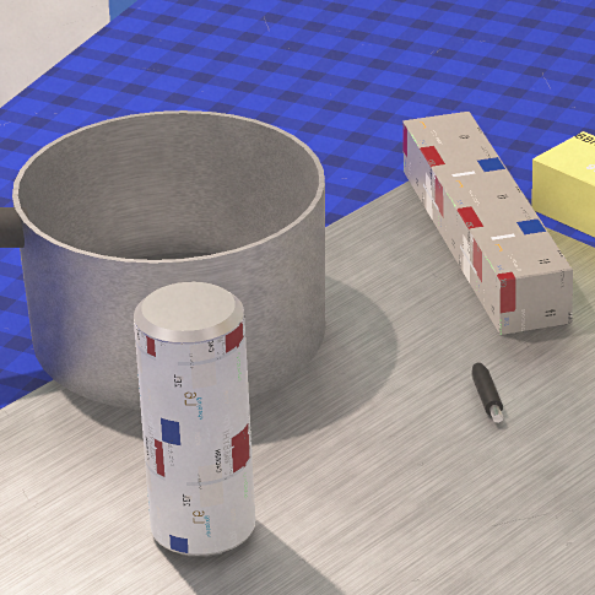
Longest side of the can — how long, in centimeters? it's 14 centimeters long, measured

14 centimeters

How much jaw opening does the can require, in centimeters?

approximately 5 centimeters

